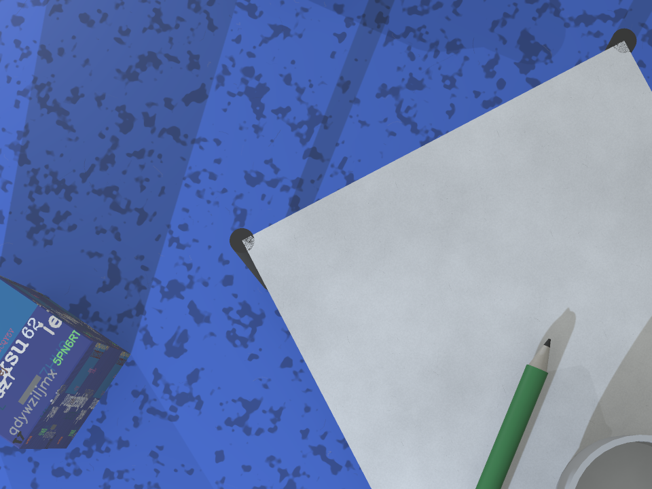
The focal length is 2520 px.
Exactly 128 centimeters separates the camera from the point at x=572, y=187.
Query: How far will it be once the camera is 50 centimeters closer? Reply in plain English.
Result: Going by the figure you gave, it's 78 centimeters.
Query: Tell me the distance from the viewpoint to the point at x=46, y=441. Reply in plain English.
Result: The depth is 148 centimeters.
